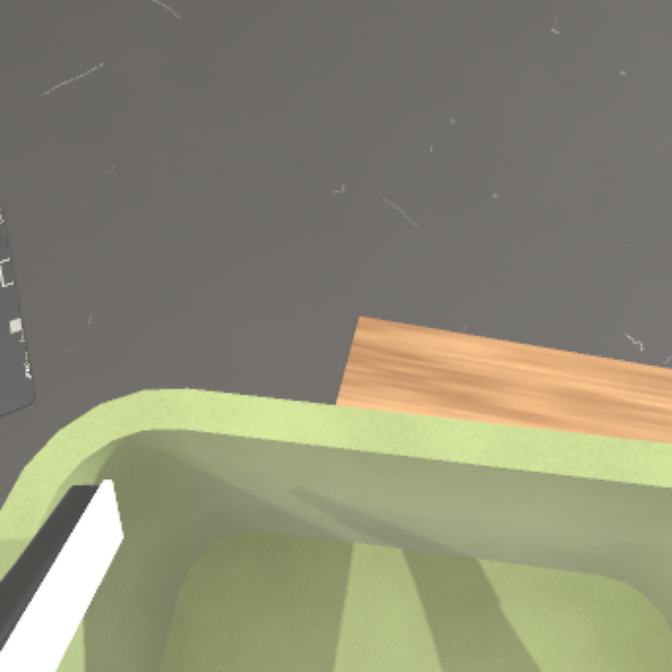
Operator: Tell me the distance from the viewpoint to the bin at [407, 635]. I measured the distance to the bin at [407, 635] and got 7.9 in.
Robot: 7.9 in
